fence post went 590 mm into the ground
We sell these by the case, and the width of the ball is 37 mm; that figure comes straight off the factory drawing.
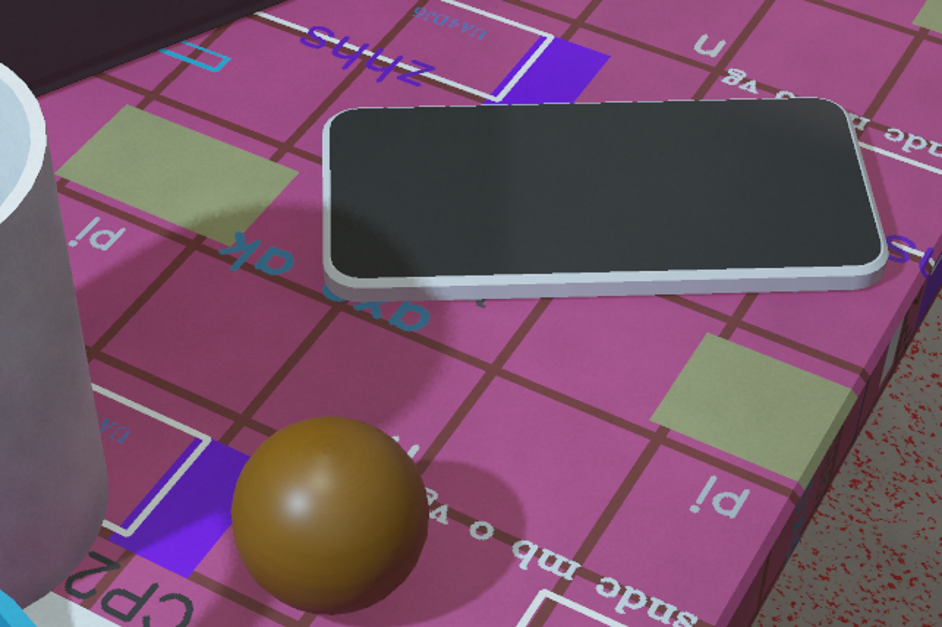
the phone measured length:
128 mm
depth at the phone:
466 mm
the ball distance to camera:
369 mm
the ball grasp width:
37 mm
